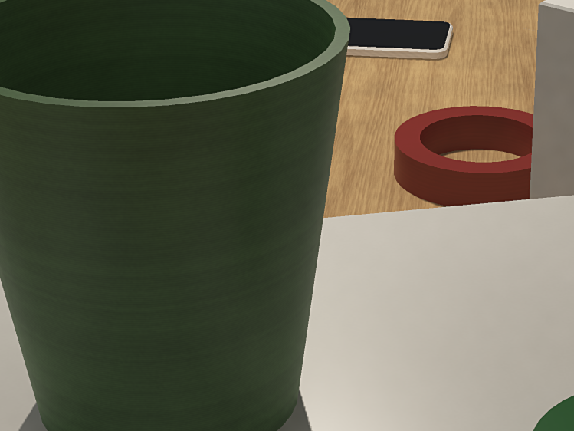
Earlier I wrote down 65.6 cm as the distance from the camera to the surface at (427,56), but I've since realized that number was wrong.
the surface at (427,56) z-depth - 116.9 cm
